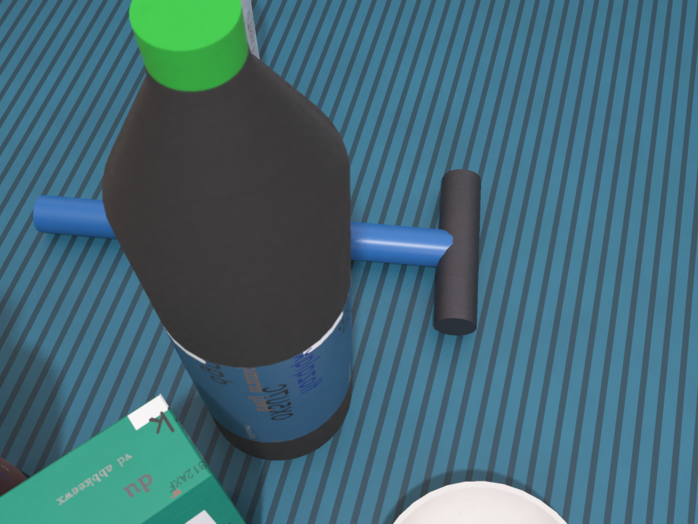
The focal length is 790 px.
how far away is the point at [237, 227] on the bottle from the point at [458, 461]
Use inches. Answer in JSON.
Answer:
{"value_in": 10.6}
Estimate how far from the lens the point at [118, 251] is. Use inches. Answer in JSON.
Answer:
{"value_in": 21}
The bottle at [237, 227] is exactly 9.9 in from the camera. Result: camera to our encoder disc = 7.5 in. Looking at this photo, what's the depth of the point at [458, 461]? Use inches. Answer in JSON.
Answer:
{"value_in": 18.4}
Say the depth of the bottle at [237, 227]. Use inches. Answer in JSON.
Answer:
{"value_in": 9.9}
